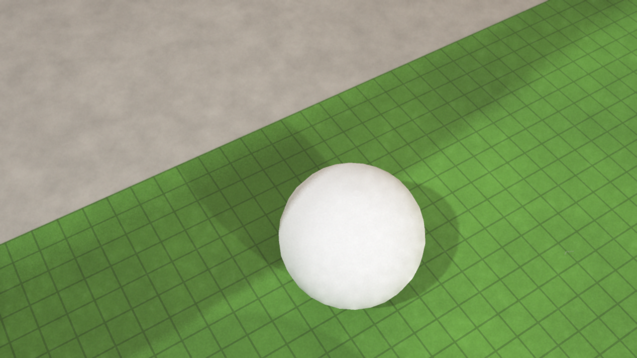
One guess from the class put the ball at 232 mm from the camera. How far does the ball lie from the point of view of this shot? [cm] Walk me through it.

Actual size ≈ 4.5 cm
Endpoints: (280, 245), (424, 227)
Apparent size = √((424 - 280)² + (245 - 227)²) = 145 px
Focal length ≈ 640 px
Distance from the camera = focal length × actual size / apparent size = 640 × 4.5 / 145 = 19.9 cm
